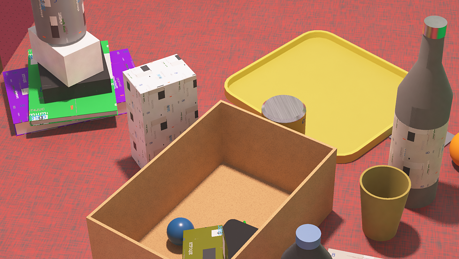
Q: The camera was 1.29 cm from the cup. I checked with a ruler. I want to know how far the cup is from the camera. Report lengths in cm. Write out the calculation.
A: 1.29 cm can't be right, so I'll go by the picture.
True size ~ 10.7 cm
Edge pixels: (385, 165), (385, 240)
Size in pixels = 240 - 165 = 75 px
Focal length ~ 910 px
Depth = focal length * true size / size in pixels = 910 * 10.7 / 75 = 129.8 cm
